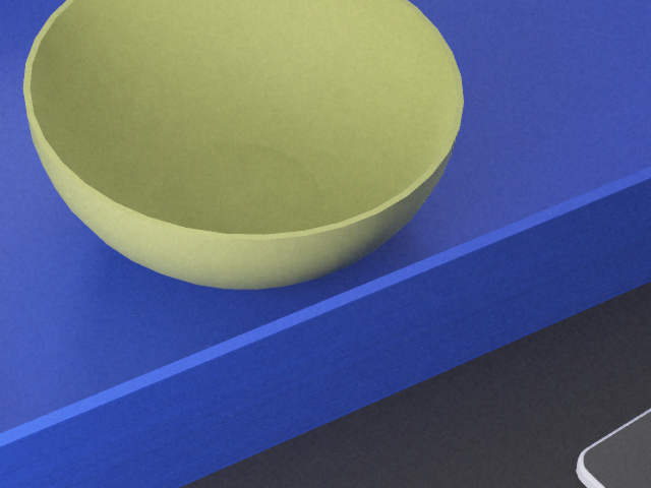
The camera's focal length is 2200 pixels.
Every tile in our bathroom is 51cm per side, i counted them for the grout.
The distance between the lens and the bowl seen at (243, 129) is 107.4cm.
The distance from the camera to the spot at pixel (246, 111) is 107.8cm.
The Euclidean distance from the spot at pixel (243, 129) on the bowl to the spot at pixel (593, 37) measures 20.2cm.
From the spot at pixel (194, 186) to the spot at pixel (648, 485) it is 26.3cm.
